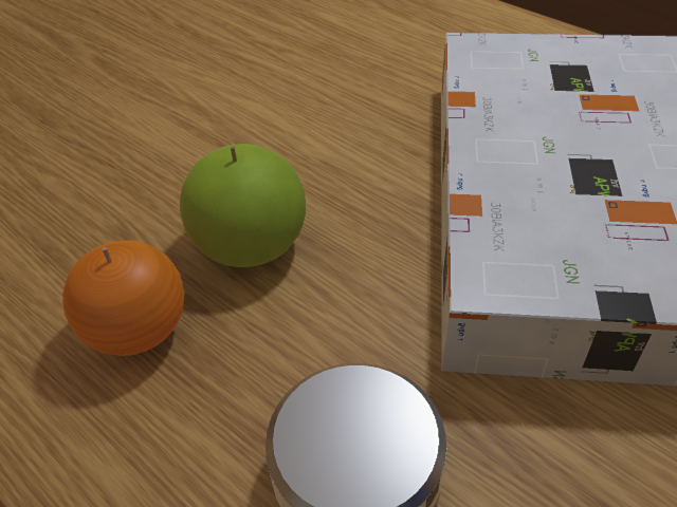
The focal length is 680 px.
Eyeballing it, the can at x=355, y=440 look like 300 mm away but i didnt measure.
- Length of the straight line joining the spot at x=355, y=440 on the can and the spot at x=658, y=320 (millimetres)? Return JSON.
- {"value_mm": 158}
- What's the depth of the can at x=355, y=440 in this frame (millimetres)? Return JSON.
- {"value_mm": 315}
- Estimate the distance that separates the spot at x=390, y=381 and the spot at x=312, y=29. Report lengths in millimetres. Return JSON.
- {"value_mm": 418}
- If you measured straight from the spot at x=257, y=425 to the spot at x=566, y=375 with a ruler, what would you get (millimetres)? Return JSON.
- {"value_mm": 169}
